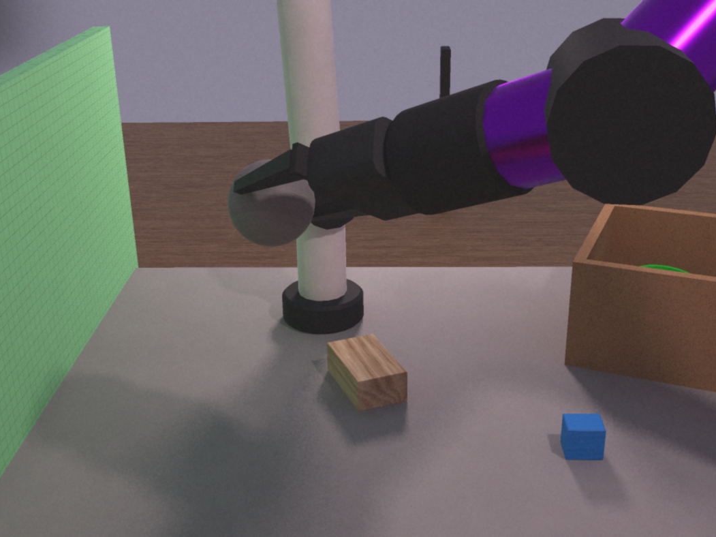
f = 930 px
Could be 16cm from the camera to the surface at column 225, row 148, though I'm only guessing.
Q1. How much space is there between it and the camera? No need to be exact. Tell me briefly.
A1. Its depth is about 506cm.

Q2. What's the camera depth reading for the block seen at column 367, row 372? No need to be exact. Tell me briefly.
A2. Somewhere near 92cm.

